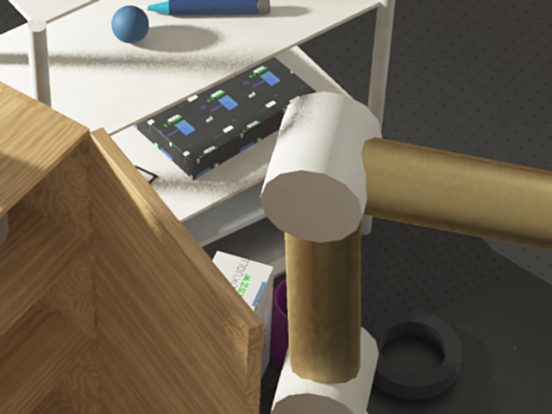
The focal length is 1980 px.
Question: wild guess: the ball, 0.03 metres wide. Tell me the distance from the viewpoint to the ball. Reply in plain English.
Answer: The ball sits 2.03 metres from the camera.

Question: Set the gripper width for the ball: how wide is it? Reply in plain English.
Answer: The ball measures 0.04 metres across.

